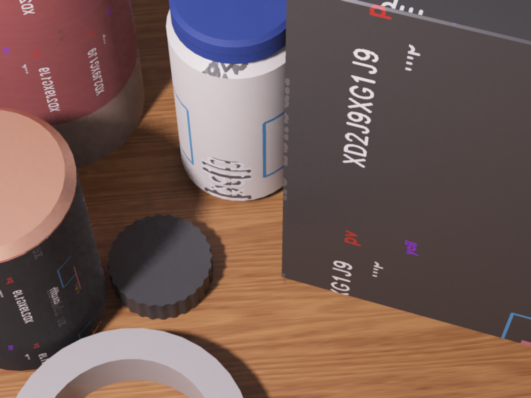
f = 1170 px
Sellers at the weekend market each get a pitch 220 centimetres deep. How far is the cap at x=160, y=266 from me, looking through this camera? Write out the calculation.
True span ≈ 4.8 cm
Endpoints: (109, 275), (212, 259)
Apparent span = √((212 - 109)² + (275 - 259)²) = 104 px
Distance = focal length · true span / apparent span = 1170 · 4.8 / 104 = 54.0 cm
